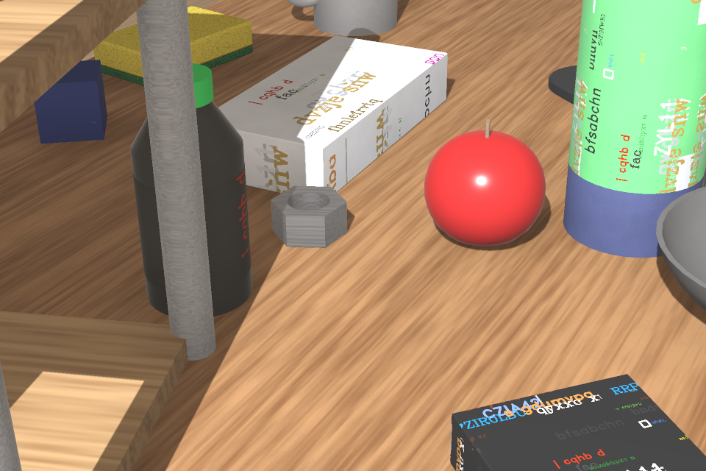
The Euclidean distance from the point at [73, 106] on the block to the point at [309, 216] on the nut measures 0.228m.
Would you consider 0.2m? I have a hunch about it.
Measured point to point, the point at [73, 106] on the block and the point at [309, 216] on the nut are 0.228m apart.
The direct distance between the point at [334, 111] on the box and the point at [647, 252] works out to 0.221m.
